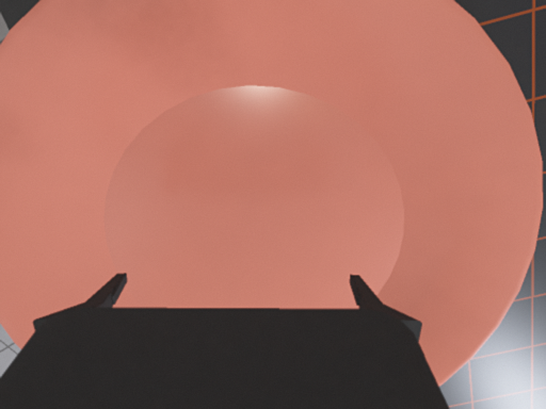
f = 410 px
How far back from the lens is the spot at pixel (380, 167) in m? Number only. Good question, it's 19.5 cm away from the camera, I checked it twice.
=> 0.195
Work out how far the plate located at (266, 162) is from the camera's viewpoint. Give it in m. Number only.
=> 0.192
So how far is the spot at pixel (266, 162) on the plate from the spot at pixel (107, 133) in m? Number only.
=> 0.071
